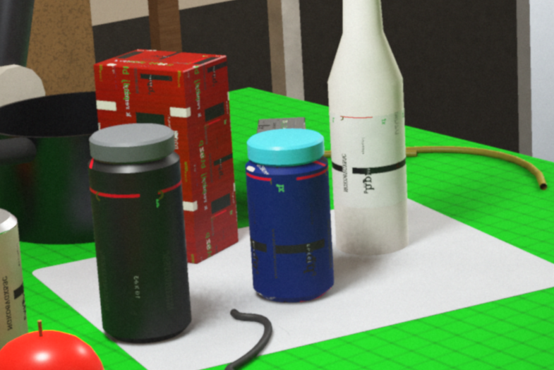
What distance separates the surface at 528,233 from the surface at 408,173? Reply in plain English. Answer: About 0.2m apart.
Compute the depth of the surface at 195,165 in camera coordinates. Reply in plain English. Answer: Depth: 1.4m.
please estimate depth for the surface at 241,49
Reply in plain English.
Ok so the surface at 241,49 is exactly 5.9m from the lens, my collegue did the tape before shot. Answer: I'll go with the given 5.9m.
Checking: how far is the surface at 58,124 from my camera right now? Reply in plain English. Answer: 1.6m from the camera.
